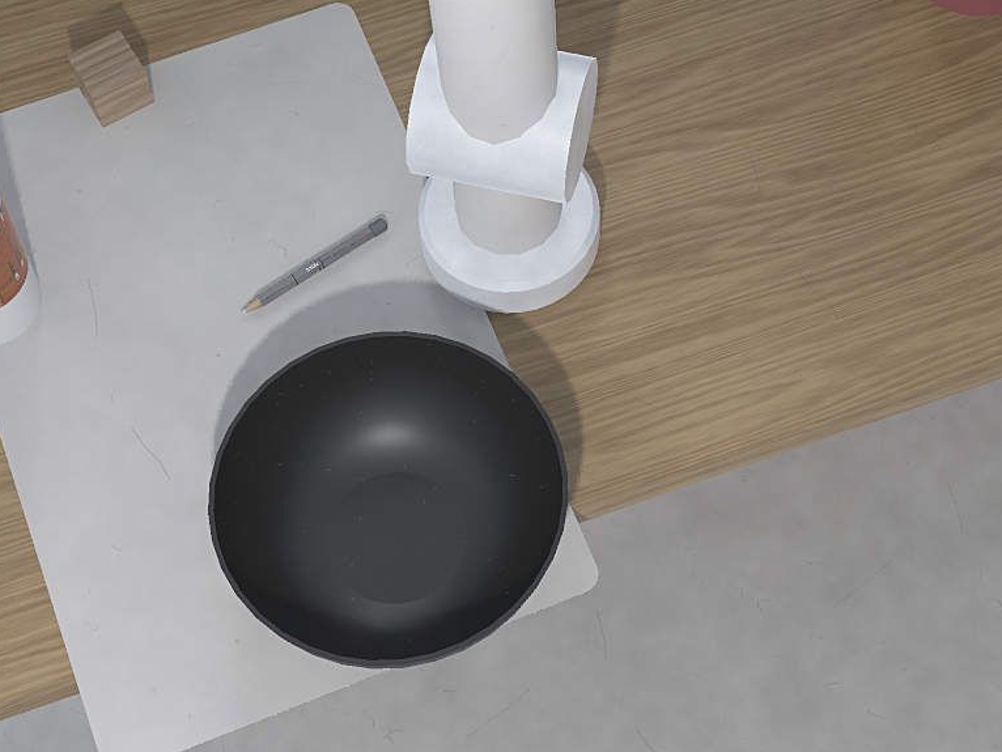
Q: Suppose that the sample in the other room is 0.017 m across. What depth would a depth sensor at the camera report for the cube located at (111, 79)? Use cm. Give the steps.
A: Physical span ~ 3.9 cm
Opposite edges: (82, 92), (140, 64)
Span in pixels = sqrt((140 - 82)**2 + (92 - 64)**2) = 64 px
Focal length ~ 2340 px
Depth = focal length * physical span / span in pixels = 2340 * 3.9 / 64 = 142.6 cm
